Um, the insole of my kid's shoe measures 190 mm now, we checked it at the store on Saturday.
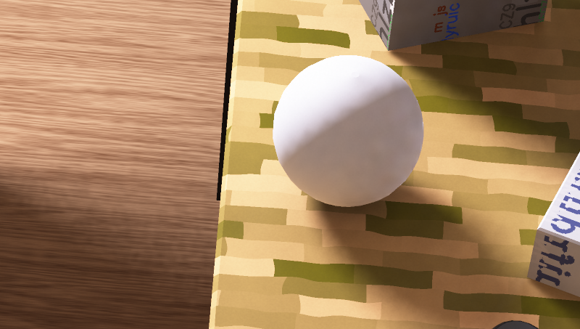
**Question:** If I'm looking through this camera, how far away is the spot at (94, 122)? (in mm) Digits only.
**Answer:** 1880

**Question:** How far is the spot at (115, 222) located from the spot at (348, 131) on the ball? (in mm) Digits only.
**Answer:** 967

